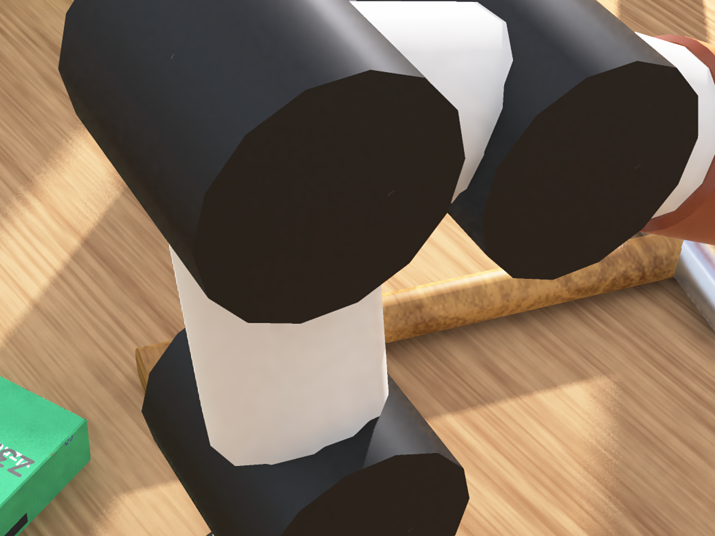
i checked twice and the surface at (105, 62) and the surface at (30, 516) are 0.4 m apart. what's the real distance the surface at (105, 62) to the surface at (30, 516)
A straight line from the surface at (105, 62) to the surface at (30, 516) would be 0.4 m long.
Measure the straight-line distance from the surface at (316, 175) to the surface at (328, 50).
The vector from the surface at (316, 175) to the surface at (328, 50) has a length of 0.041 m.
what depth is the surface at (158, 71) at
Measured from the camera, the surface at (158, 71) is 0.54 m away.
